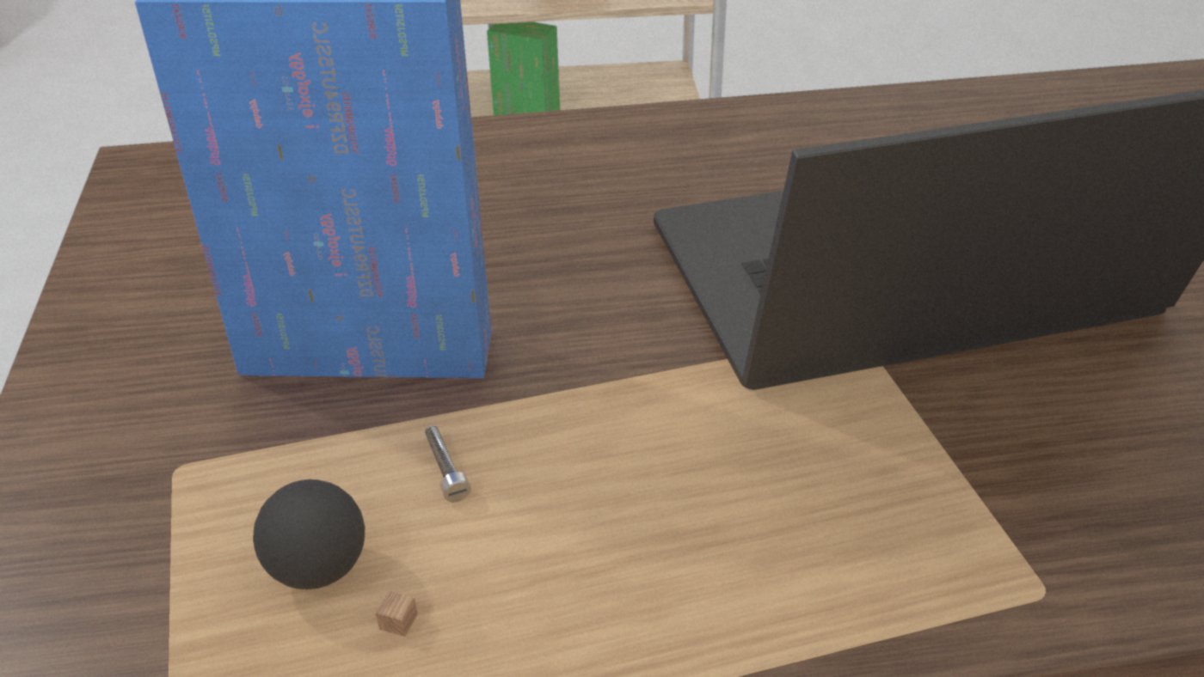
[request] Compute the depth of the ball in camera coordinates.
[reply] around 26.5 inches
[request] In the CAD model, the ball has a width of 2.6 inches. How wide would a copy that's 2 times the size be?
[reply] 5.2 inches
